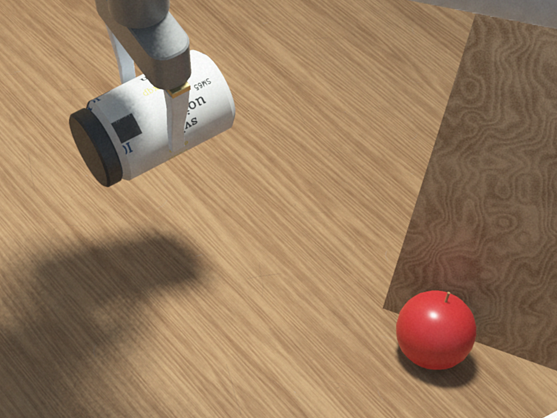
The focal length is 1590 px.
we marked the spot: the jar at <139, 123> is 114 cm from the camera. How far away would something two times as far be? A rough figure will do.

228 cm

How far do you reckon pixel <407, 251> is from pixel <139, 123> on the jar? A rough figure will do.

roughly 25 cm

